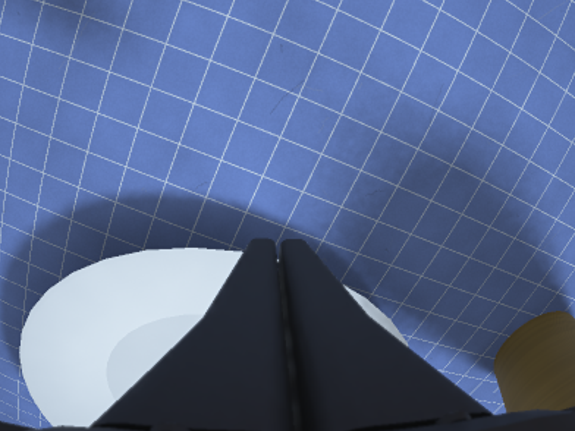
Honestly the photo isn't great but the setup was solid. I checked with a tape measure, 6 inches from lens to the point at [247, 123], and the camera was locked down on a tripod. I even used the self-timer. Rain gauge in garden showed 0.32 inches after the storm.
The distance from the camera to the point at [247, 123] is 6 inches.
